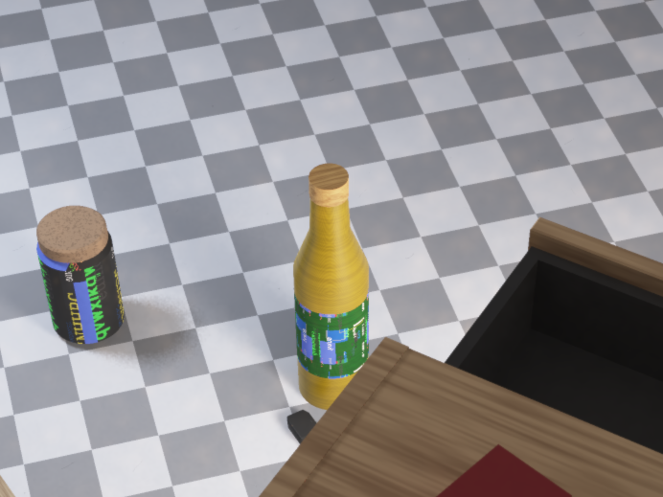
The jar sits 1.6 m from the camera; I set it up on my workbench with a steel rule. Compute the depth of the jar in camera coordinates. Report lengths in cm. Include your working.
Distance = 160.0 cm (as stated)
So the depth is 160.0 cm.
